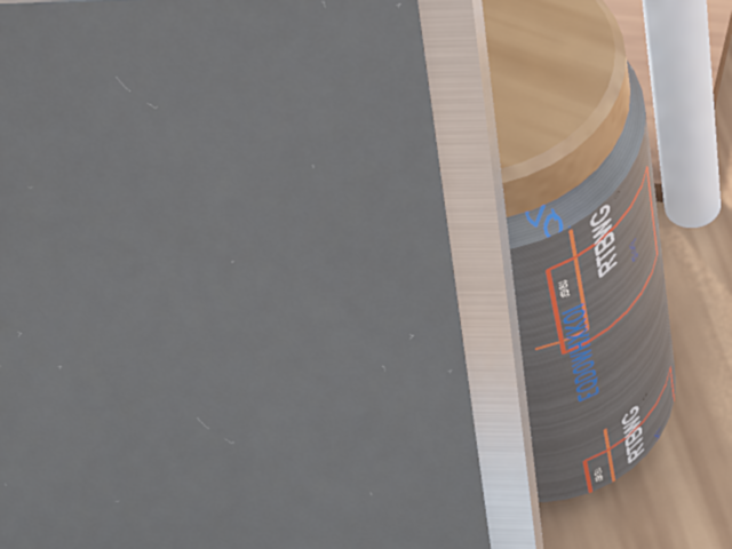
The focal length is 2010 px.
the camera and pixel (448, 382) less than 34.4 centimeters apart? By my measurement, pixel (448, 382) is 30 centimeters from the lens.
Yes
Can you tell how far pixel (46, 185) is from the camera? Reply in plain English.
The depth is 29.2 centimeters.
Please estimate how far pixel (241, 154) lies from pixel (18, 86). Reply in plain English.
3.3 centimeters
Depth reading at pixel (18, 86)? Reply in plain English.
It's 28.2 centimeters away.
